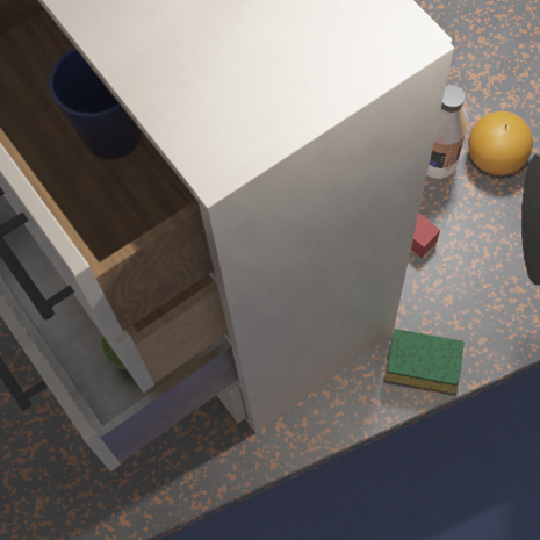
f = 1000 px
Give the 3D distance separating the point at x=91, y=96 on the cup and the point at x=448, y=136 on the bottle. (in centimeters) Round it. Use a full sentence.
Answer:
In the real scene, the point at x=91, y=96 on the cup and the point at x=448, y=136 on the bottle are separated by 53 cm, point to point.
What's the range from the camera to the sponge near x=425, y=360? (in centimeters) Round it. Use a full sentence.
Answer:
Relative to the camera, the sponge near x=425, y=360 sits at a depth of 119 cm.
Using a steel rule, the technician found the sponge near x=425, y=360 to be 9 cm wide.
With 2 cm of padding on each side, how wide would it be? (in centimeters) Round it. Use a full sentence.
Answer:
That comes to 13 cm.
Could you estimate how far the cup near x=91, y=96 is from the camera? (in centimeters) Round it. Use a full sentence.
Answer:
Along the camera's viewing axis, the cup near x=91, y=96 is 87 cm out.
